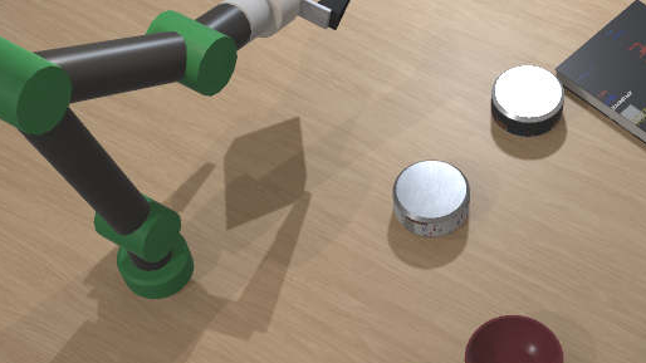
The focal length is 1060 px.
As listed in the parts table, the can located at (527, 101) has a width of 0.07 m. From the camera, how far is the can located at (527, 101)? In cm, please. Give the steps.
Physical size = 7.0 cm, as given
Opposite edges: (492, 101), (563, 101)
Size in the image = 563 - 492 = 71 px
Depth = focal length · physical size / size in the image = 1060 · 7.0 / 71 = 104.5 cm
